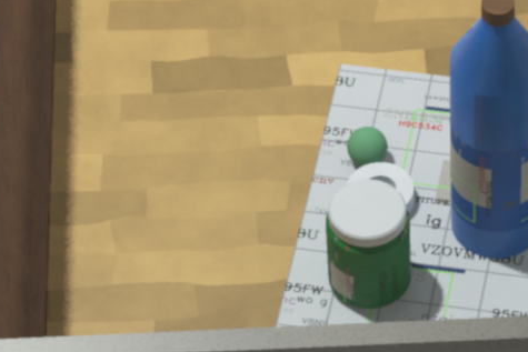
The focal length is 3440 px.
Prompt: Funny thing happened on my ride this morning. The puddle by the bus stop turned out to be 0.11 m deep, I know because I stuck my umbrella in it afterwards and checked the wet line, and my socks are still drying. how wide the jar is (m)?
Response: 0.08 m

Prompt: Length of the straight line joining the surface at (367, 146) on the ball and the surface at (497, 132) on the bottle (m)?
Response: 0.22 m

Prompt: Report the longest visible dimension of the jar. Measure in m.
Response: 0.12 m

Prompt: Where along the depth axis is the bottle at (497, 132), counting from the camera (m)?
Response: 3.14 m

